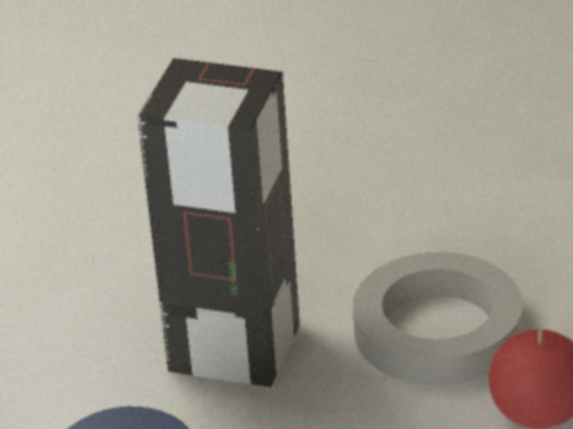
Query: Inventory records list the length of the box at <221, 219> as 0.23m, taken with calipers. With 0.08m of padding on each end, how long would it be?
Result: 0.39m
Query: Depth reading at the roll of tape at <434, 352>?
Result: 1.54m
